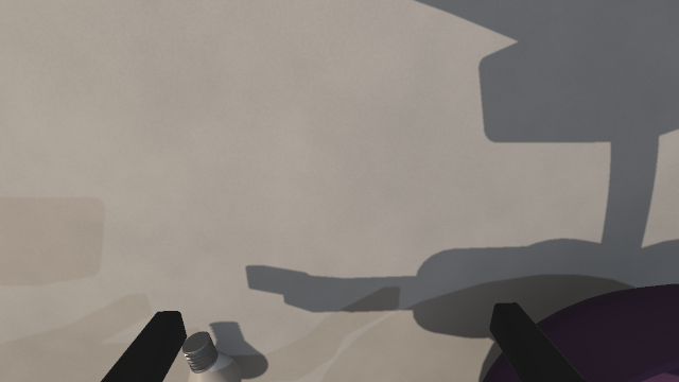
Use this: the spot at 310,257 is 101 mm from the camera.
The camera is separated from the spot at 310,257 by 101 mm.
